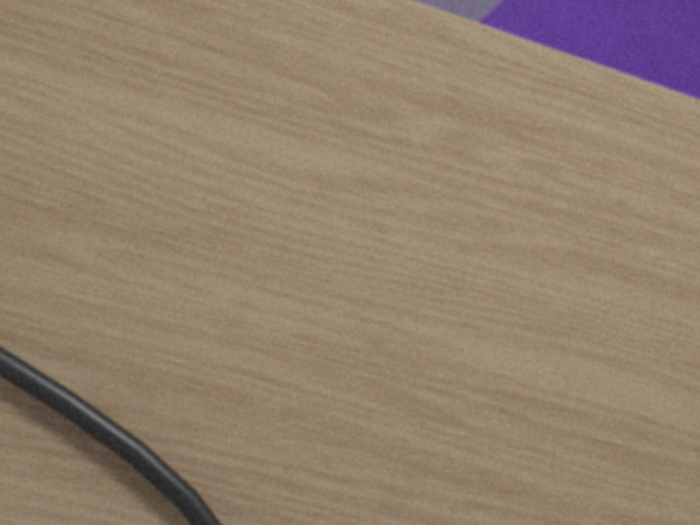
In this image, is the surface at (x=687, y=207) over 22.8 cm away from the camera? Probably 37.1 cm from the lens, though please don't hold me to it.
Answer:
Yes.
